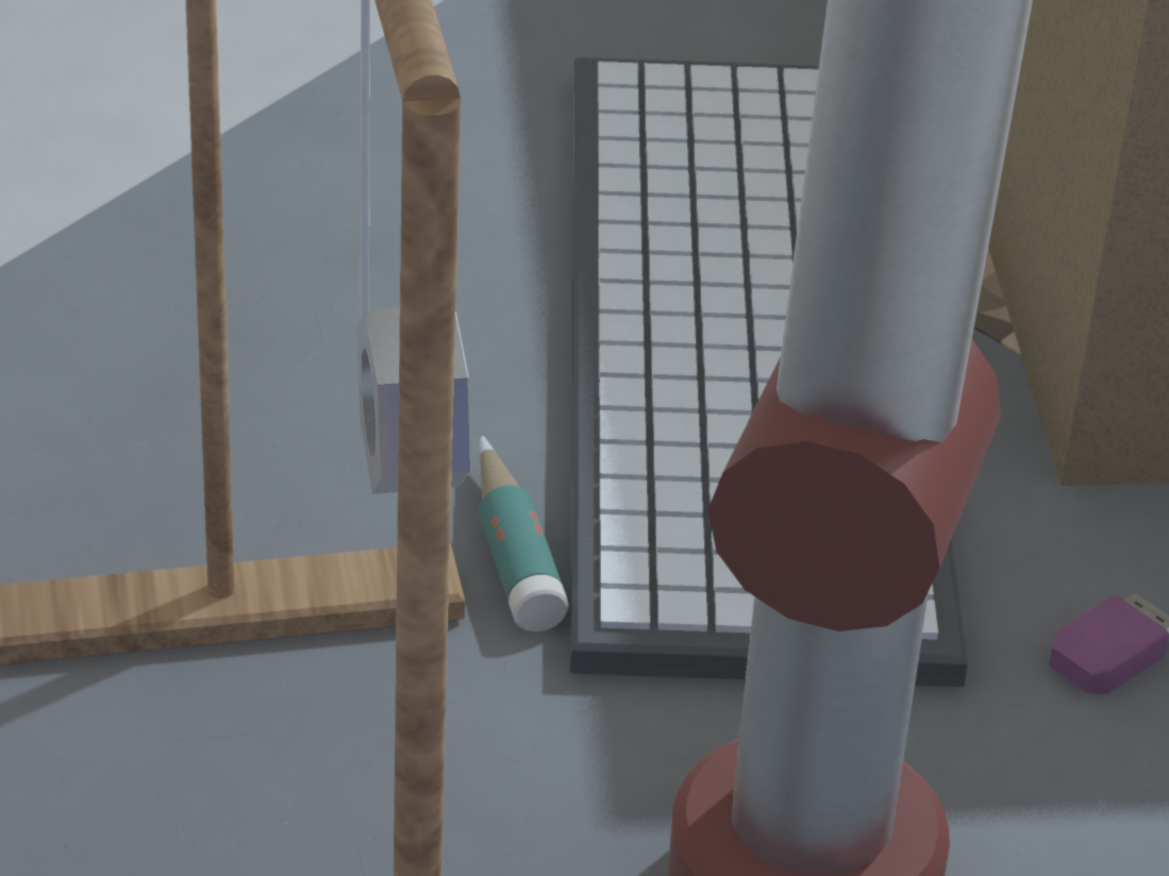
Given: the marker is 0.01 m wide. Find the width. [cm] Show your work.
Physical span = 1.0 cm (as stated)
Answer: 1.0 cm
